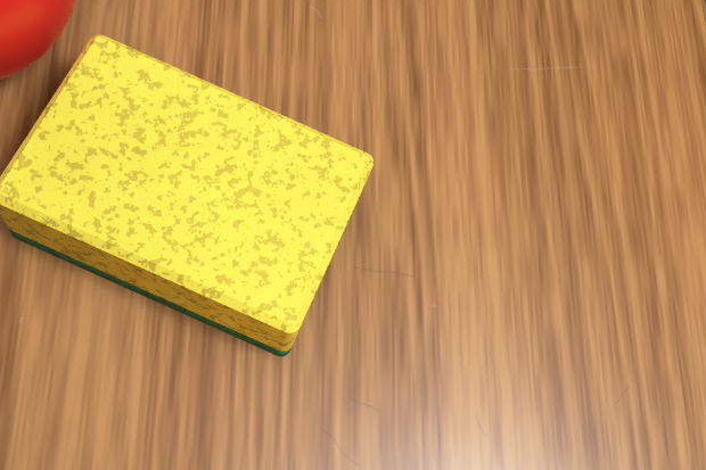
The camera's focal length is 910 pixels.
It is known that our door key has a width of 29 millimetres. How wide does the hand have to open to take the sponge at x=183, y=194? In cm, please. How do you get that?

Distance from the camera: about 24.3 cm
Edge pixels: (34, 125), (331, 258)
Apparent size = sqrt((331 - 34)^2 + (258 - 125)^2) = 325 px
Actual size = distance from the camera * apparent size / focal length = 24.3 * 325 / 910 = 8.7 cm
